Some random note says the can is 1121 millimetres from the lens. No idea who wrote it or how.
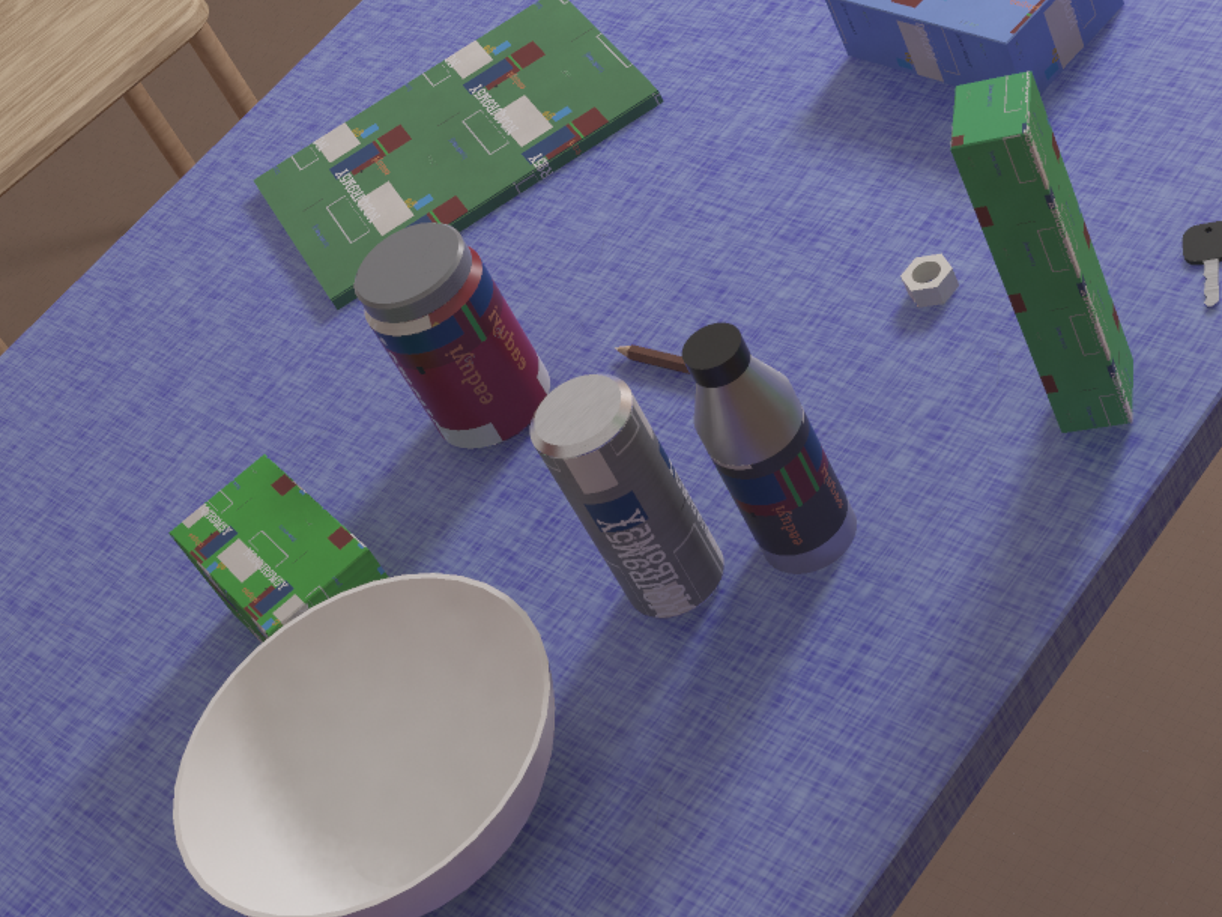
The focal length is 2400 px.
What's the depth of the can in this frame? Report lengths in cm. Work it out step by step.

Physical size: about 5.2 cm
Endpoints: (582, 524), (674, 469)
Apparent size = sqrt((674 - 582)^2 + (524 - 469)^2) = 107 px
Depth = focal length * physical size / apparent size = 2400 * 5.2 / 107 = 116.6 cm
